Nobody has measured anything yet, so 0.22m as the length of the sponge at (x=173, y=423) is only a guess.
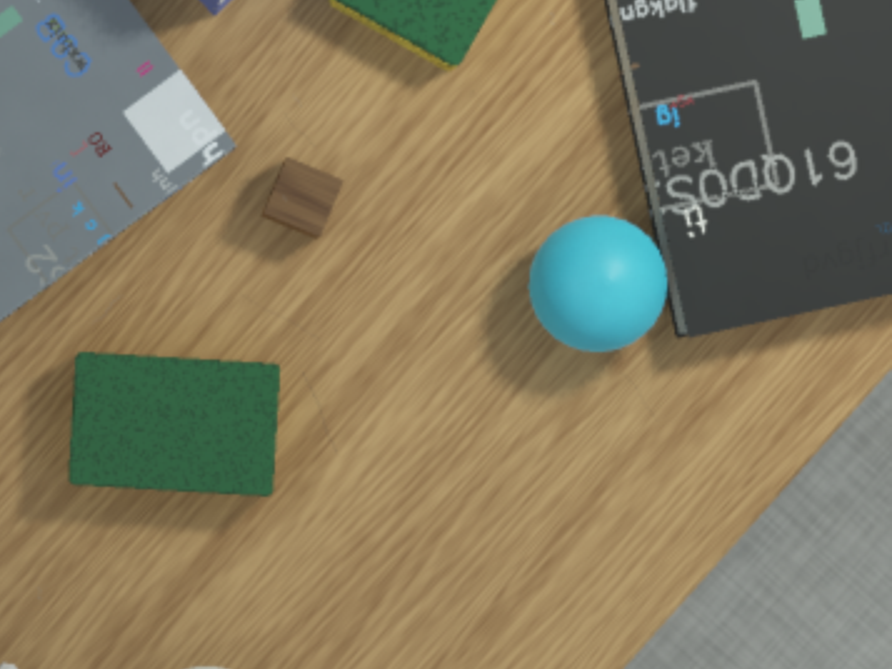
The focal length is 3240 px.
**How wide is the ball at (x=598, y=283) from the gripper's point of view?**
0.05m.

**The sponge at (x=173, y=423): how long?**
0.08m.

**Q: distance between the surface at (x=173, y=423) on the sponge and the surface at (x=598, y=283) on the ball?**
0.18m.

